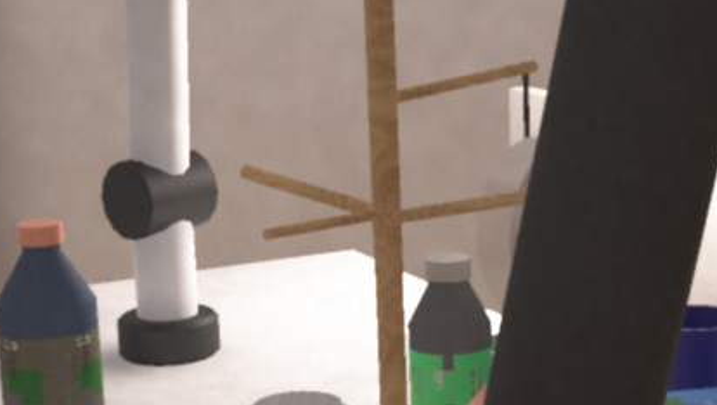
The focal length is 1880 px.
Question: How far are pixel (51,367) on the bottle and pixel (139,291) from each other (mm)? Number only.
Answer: 328

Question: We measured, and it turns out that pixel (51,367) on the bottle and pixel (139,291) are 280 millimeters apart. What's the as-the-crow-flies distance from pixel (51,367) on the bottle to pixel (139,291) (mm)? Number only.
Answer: 280

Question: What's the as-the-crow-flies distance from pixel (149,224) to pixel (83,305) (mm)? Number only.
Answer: 240

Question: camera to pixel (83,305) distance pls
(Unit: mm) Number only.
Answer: 1048

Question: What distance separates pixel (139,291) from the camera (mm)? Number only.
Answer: 1319

